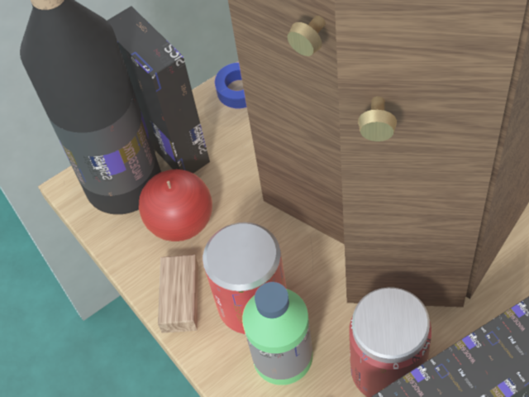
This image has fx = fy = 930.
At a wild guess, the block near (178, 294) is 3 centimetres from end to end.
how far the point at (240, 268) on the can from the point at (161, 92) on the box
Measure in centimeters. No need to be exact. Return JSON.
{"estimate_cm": 20}

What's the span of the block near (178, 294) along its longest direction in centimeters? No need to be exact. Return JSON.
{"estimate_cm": 8}

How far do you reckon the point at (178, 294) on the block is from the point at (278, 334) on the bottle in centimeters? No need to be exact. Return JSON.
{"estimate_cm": 16}

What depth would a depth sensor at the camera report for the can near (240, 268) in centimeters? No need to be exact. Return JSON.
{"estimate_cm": 88}

